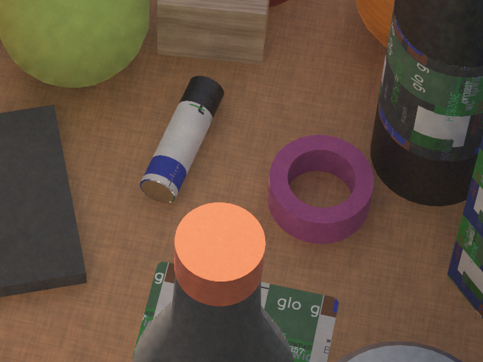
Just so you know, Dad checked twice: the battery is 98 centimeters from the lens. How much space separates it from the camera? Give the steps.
Depth ~ 98.0 cm (your figure)
No estimate is needed, so the answer is 98.0 cm.
